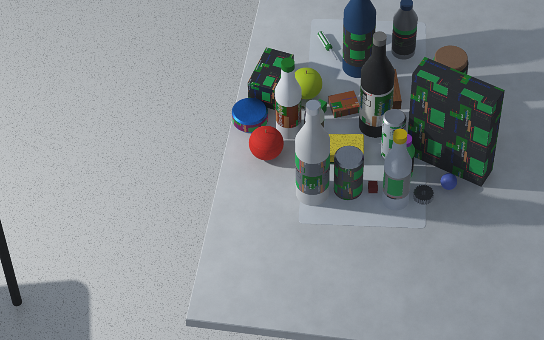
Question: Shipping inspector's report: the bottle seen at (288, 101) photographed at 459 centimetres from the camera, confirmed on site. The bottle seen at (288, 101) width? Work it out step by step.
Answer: Depth = 459.0 cm, as given
Edges: (275, 98), (301, 98)
Size in pixels = 301 − 275 = 26 px
Focal length ≈ 1510 px
Actual size = depth × size in pixels / focal length = 459.0 × 26 / 1510 = 7.9 cm
